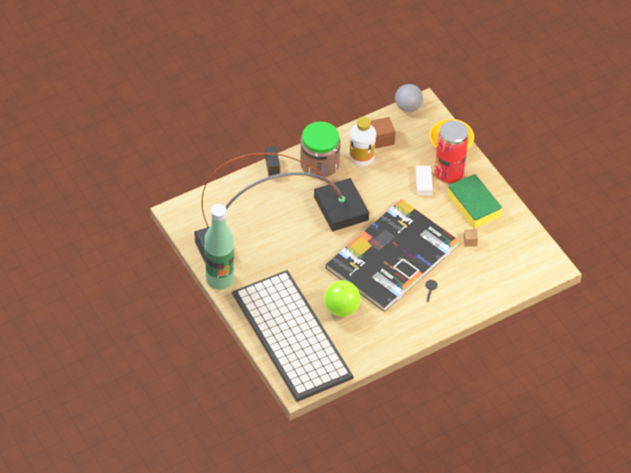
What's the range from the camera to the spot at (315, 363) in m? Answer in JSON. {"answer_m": 4.39}
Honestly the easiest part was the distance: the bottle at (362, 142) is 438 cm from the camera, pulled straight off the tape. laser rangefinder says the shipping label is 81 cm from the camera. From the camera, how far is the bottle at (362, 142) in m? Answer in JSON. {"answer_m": 4.38}
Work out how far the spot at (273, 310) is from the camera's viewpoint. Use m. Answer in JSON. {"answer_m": 4.19}
